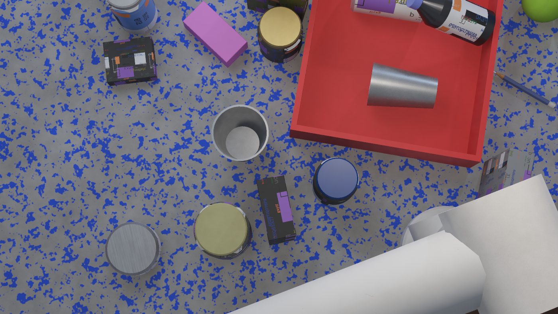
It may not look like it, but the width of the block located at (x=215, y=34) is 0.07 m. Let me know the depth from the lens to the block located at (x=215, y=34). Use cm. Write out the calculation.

Physical size = 7.0 cm (given)
Opposite edges: (204, 45), (226, 22)
Size in the image = √((226 − 204)² + (45 − 22)²) = 32 px
Focal length ≈ 860 px
Depth = focal length × physical size / size in the image = 860 × 7.0 / 32 = 188.1 cm
